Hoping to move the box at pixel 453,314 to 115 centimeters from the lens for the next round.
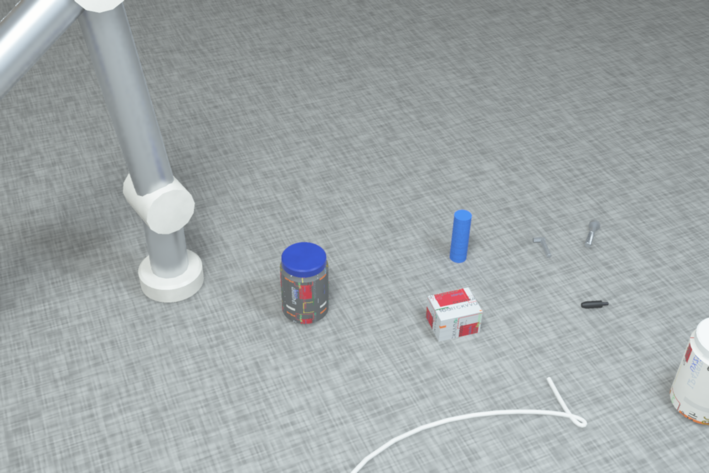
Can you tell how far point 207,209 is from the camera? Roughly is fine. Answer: 153 centimeters.
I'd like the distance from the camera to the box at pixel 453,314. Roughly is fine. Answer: 127 centimeters.
